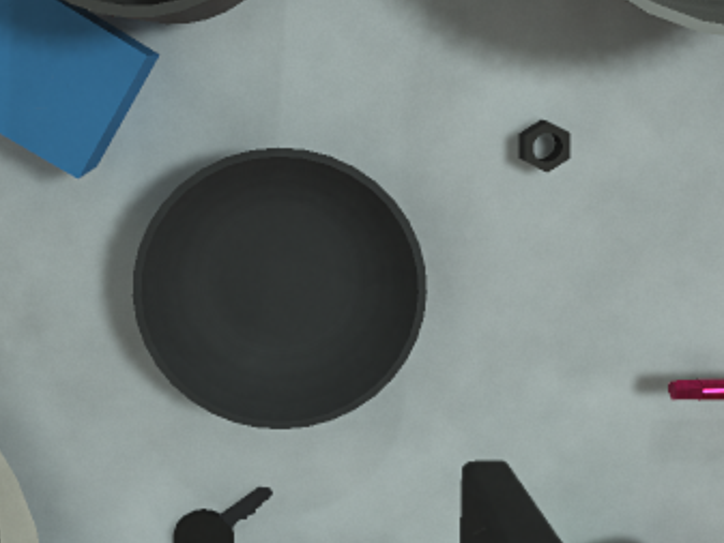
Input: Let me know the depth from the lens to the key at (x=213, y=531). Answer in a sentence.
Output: In camera coordinates, the key at (x=213, y=531) has a depth of 335mm.
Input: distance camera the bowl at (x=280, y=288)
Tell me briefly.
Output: The scene depth at the bowl at (x=280, y=288) is 309mm.
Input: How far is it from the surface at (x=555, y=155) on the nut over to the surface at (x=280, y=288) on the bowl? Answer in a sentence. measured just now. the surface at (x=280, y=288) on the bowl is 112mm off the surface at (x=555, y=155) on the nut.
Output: Between the surface at (x=555, y=155) on the nut and the surface at (x=280, y=288) on the bowl, the distance is 112mm.
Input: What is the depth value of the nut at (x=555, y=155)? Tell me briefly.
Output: The nut at (x=555, y=155) is at a depth of 304mm.
